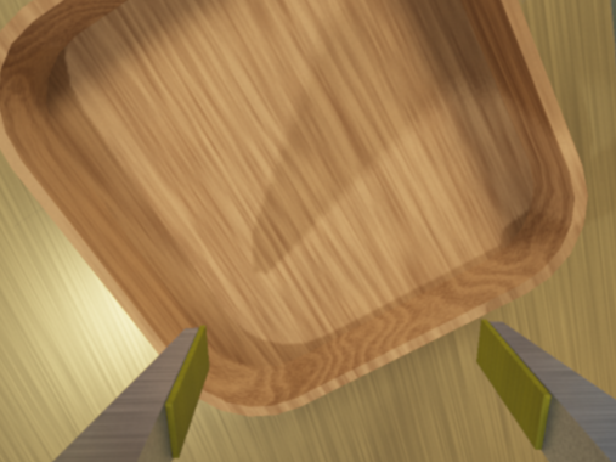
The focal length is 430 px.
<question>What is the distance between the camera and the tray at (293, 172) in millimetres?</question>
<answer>131 mm.</answer>
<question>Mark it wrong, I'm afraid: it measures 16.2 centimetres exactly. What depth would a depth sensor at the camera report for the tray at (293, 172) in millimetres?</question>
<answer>162 mm.</answer>
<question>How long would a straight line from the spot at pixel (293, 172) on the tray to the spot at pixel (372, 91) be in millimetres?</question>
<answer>40 mm.</answer>
